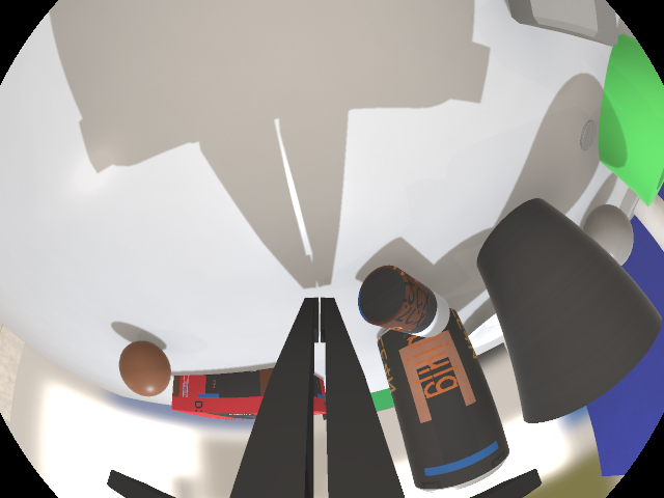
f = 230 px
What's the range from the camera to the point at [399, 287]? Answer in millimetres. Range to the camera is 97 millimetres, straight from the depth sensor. 97 millimetres
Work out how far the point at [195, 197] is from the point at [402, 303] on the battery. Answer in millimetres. 90 millimetres
